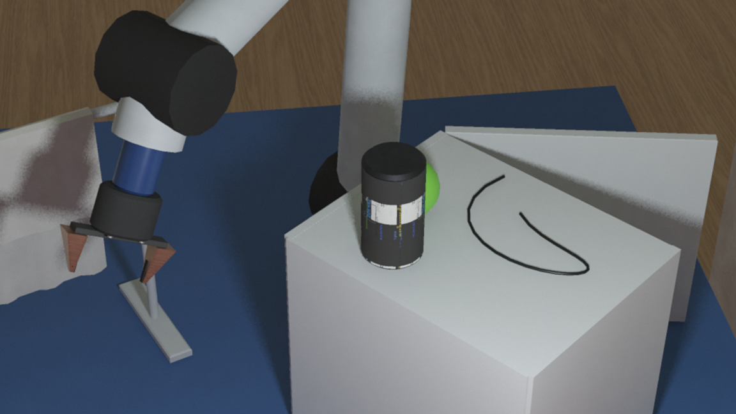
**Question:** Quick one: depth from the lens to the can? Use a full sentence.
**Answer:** The z-distance from the camera to the can is 5.1 ft.

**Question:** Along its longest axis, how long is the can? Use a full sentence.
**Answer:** The overall length of the can works out to 0.4 ft.

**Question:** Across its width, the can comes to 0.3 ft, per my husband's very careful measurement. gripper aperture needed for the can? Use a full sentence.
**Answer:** In reality, the can is 0.3 ft wide.

